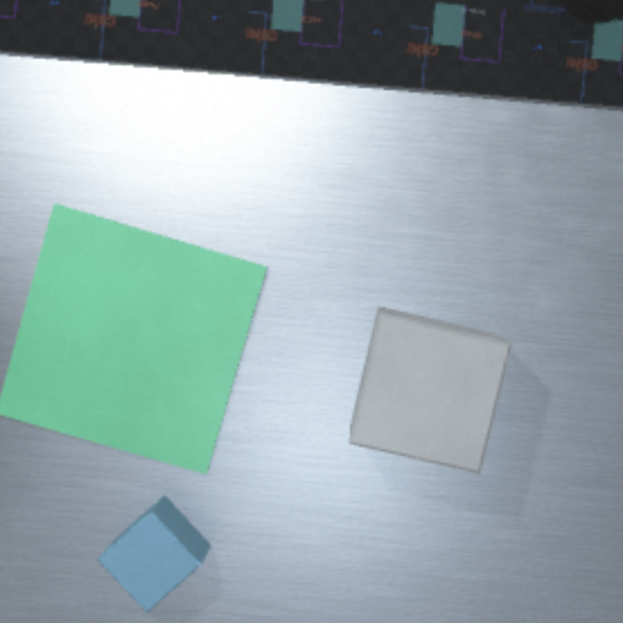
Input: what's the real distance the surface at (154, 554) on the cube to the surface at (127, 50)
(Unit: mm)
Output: 840 mm
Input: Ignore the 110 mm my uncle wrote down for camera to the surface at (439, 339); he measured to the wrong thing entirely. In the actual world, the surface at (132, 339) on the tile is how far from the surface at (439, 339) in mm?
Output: 138 mm
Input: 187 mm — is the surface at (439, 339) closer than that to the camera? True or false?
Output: false
